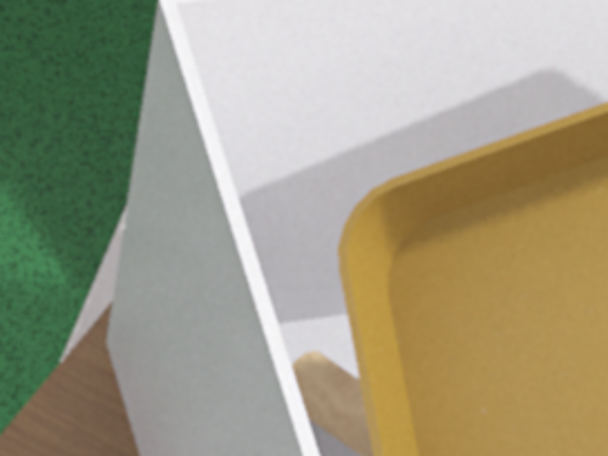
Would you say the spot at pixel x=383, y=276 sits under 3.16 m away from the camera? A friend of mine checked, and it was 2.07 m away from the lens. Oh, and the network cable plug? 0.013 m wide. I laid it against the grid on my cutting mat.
Yes.

